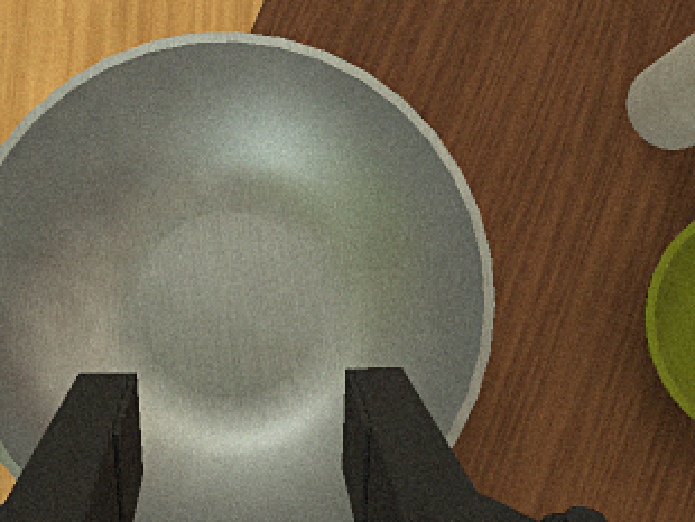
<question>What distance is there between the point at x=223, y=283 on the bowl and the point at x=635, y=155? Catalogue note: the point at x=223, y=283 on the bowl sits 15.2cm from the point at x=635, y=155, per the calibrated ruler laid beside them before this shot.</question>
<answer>I'll go with the given 15.2cm.</answer>
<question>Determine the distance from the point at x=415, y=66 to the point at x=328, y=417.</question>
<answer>I get 12.7cm.</answer>
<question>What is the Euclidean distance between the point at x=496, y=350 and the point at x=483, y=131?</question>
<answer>I get 7.7cm.</answer>
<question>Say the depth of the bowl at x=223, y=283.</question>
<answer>The camera is 24.6cm from the bowl at x=223, y=283.</answer>
